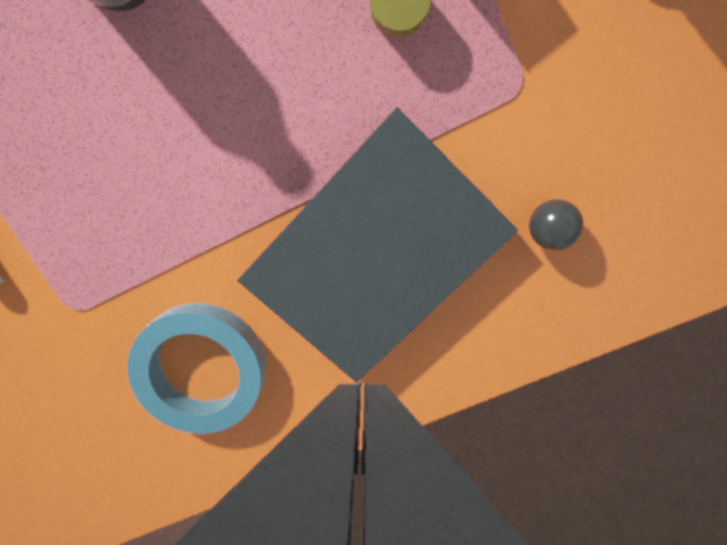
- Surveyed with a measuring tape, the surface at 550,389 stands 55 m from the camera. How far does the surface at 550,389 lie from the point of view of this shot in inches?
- It looks closer to 54.9 in, so I'd double-check that 55 m.
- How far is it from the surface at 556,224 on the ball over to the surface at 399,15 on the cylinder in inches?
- ~7.2 in
